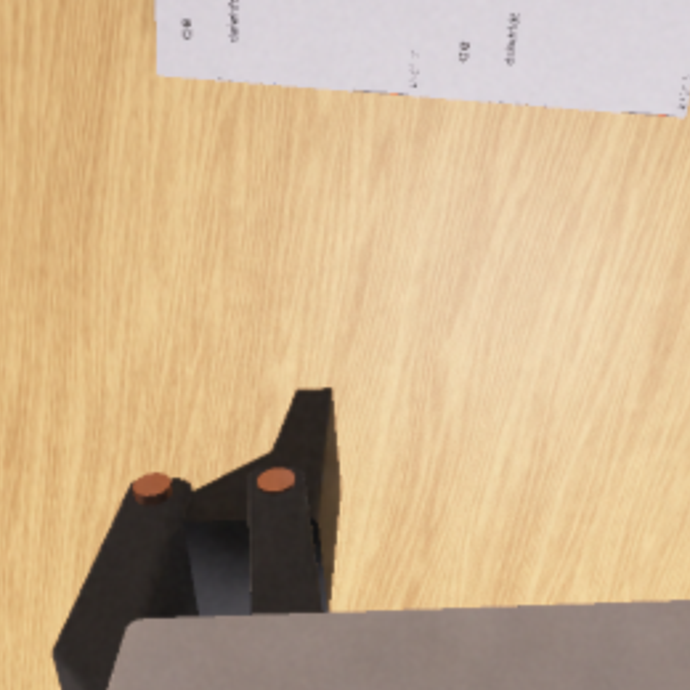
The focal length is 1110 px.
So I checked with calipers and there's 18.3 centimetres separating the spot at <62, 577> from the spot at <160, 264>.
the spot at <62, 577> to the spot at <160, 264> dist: 18.3 centimetres.
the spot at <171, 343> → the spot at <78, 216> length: 6.9 centimetres.
